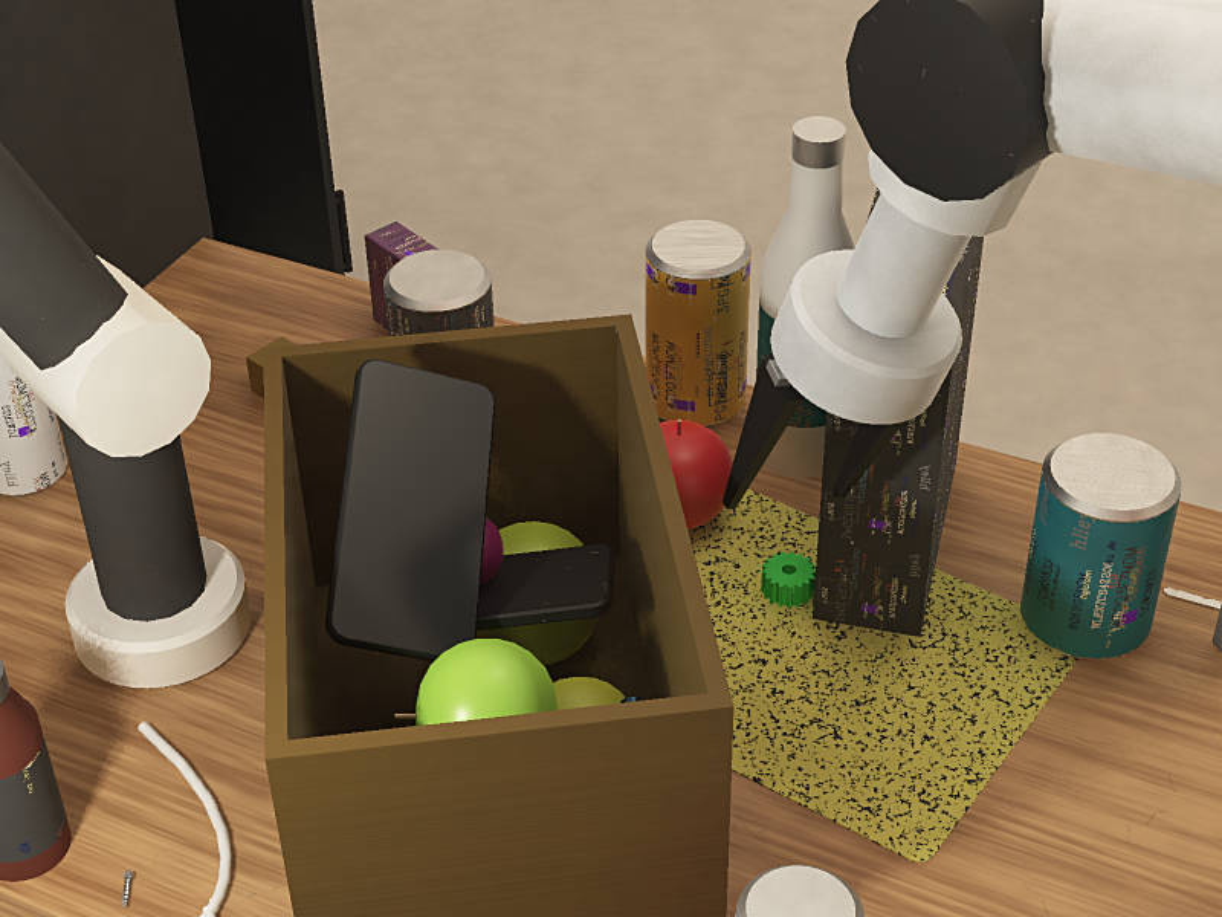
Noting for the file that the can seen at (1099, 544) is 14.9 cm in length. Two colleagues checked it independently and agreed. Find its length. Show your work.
Actual size = 14.9 cm (your figure)
Answer: 14.9 cm
